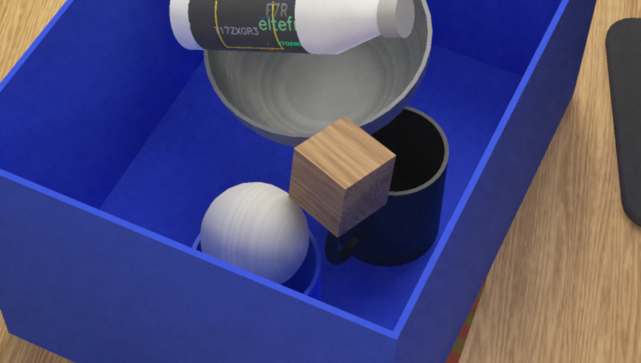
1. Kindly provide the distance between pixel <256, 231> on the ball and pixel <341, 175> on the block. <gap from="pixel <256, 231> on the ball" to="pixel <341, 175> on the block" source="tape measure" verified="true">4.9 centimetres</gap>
It's 4.9 centimetres, as stated.
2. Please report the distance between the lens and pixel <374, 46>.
Depth: 74.6 centimetres.
